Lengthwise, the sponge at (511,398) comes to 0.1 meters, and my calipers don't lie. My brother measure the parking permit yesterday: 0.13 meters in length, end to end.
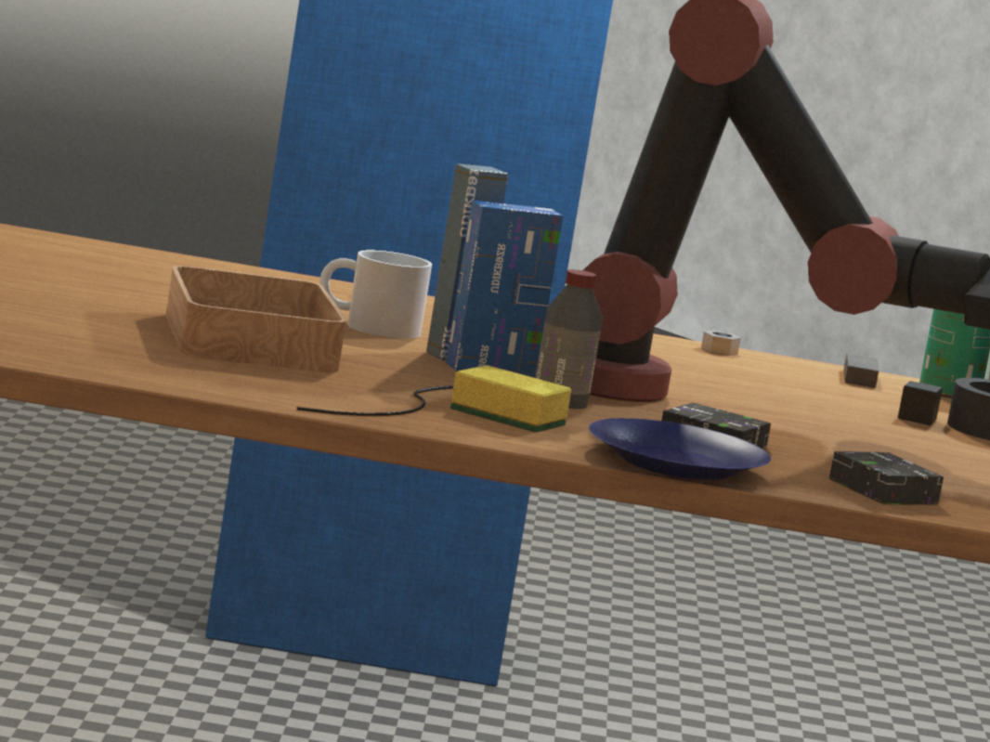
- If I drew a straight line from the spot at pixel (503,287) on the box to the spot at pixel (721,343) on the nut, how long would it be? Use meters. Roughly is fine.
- ~0.4 meters
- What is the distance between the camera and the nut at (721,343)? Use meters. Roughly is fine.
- ~3 meters
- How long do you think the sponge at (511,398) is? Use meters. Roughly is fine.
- 0.1 meters
